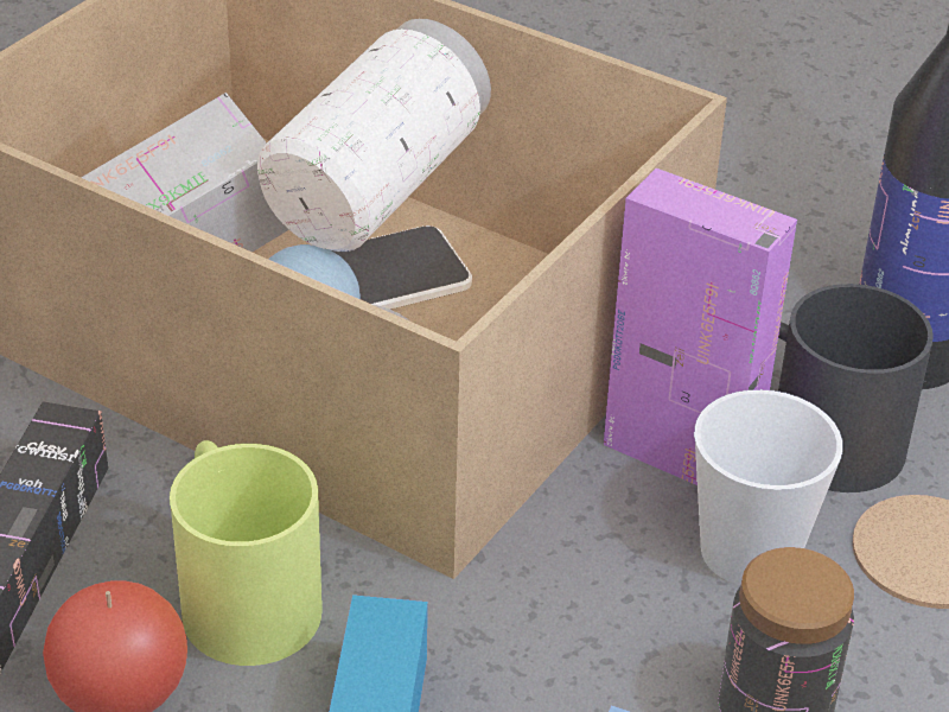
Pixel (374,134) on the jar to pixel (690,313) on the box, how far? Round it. 9 in
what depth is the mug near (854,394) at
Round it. 45 in
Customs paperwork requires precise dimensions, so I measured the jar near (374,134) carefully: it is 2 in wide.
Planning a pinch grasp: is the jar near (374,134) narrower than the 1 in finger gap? No
